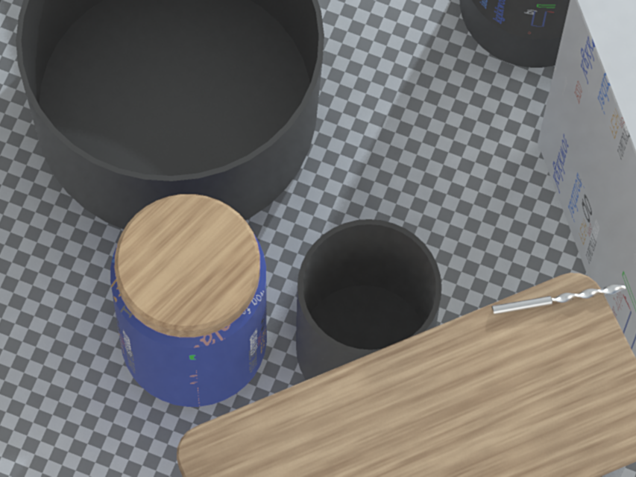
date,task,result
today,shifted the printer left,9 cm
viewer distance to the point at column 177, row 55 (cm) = 164
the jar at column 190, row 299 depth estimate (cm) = 145
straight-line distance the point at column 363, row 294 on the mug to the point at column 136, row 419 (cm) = 15
